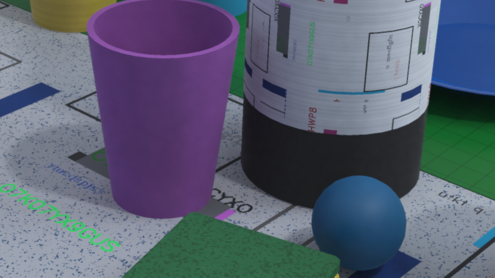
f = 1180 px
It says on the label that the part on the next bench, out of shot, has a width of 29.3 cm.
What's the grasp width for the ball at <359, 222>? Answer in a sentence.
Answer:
Edge to edge, the ball at <359, 222> spans 3.9 cm.
